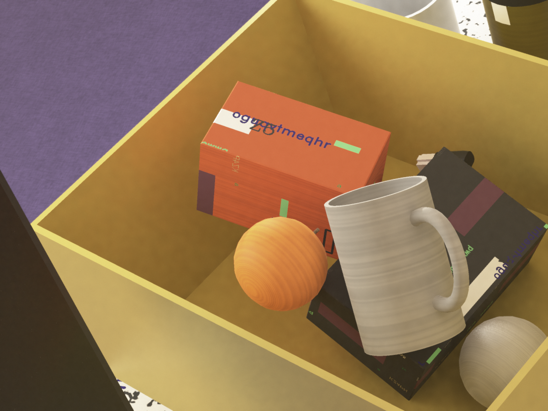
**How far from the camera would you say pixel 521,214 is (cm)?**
116.6 cm.

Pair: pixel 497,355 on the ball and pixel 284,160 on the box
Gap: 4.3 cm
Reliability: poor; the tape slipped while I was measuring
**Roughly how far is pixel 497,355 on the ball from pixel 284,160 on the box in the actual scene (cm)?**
20.4 cm.

